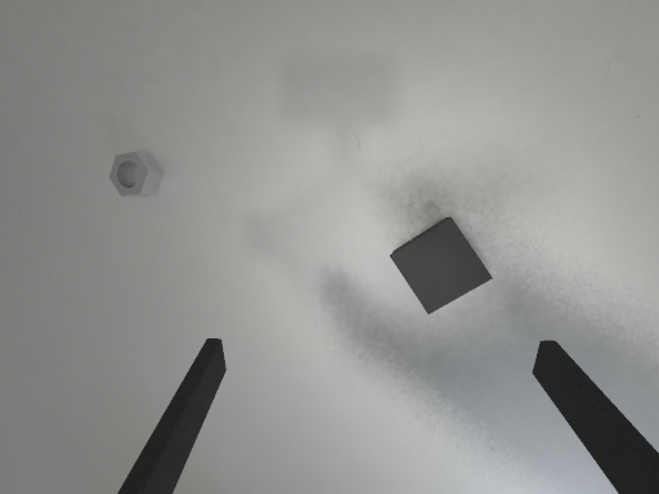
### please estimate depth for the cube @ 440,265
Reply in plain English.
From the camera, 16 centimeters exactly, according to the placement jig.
The depth of the cube @ 440,265 is 16 centimeters.

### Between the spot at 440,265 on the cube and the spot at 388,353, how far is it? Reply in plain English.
Between the spot at 440,265 on the cube and the spot at 388,353, the distance is 7 centimeters.

